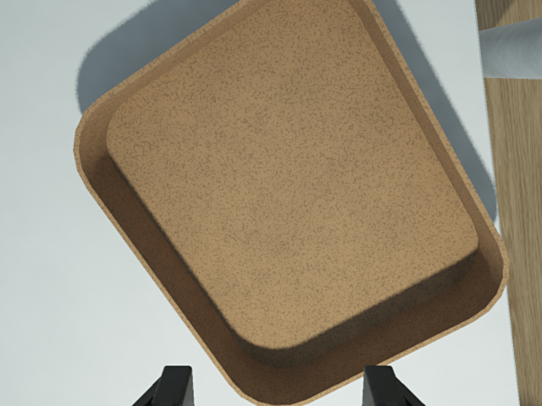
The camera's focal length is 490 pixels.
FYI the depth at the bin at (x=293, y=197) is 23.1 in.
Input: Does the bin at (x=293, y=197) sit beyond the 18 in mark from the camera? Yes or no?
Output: Yes
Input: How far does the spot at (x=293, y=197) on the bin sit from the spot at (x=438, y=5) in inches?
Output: About 10.4 in
